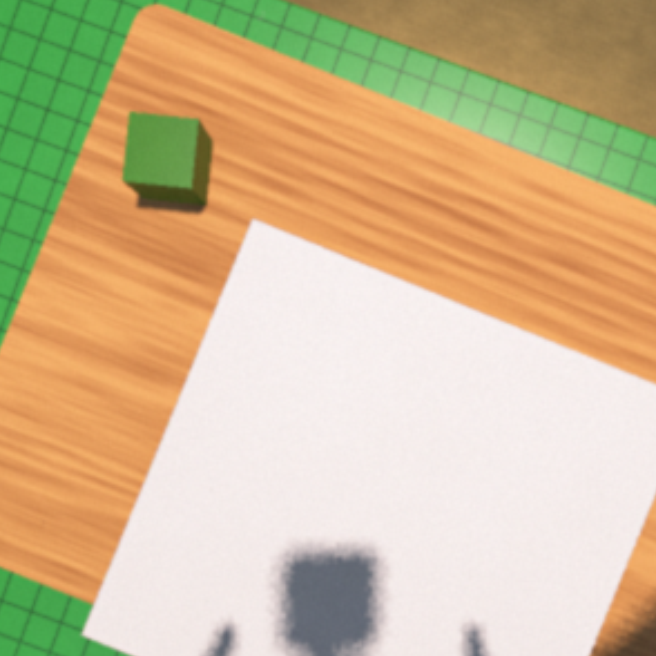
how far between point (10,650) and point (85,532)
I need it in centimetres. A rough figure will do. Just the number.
7

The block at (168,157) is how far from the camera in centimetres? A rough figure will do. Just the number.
37

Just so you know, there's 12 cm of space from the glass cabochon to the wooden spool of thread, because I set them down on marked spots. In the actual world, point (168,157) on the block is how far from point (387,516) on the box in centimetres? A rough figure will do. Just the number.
18

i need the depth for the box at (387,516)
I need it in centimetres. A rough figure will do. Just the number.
35

